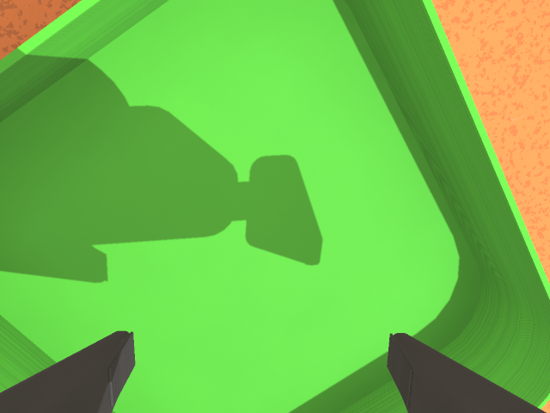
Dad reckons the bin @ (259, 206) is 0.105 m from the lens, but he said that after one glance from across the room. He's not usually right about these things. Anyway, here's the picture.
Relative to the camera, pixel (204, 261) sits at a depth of 0.186 m.
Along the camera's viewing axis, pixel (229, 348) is 0.204 m out.
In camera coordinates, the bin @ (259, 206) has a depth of 0.18 m.
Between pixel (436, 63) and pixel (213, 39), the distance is 0.083 m.
